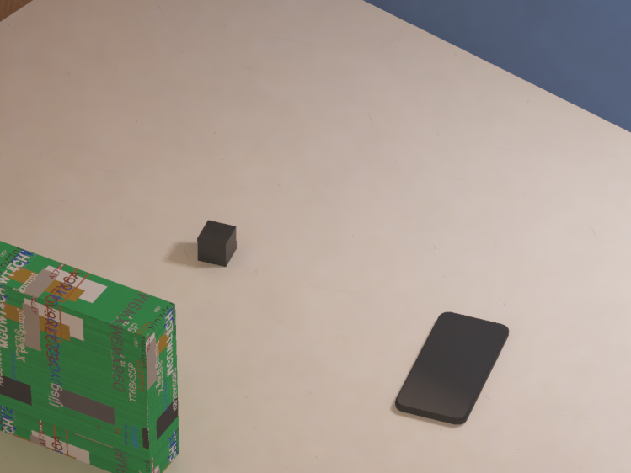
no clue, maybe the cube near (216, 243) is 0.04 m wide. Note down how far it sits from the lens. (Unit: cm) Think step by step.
True size ≈ 4.1 cm
Edges: (197, 238), (236, 248)
Size in pixels = √((236 − 197)² + (248 − 238)²) = 40 px
Focal length ≈ 3990 px
Distance from the camera = focal length × true size / size in pixels = 3990 × 4.1 / 40 = 409.0 cm
